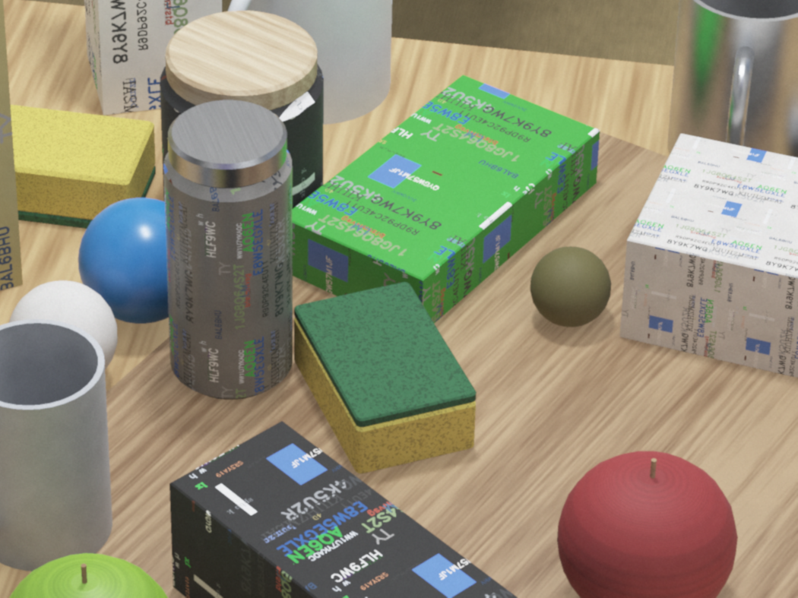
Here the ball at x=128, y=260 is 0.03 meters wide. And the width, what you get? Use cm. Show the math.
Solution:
Real span = 3.0 cm (given)
There's nothing to calculate: the width is 3.0 cm.
